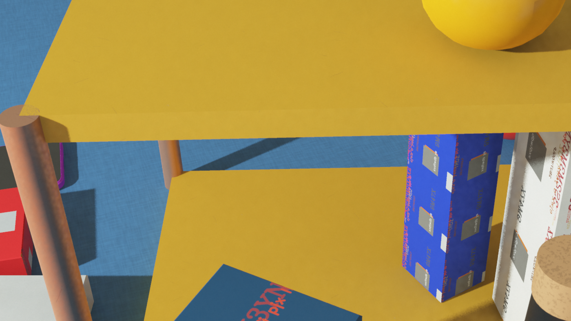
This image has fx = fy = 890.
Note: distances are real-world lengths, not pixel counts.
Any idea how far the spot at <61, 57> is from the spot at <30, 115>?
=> 47 mm
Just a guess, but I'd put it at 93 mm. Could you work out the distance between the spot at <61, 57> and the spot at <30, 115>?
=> 47 mm
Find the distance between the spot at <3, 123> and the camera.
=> 363 mm
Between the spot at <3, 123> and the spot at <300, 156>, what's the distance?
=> 435 mm
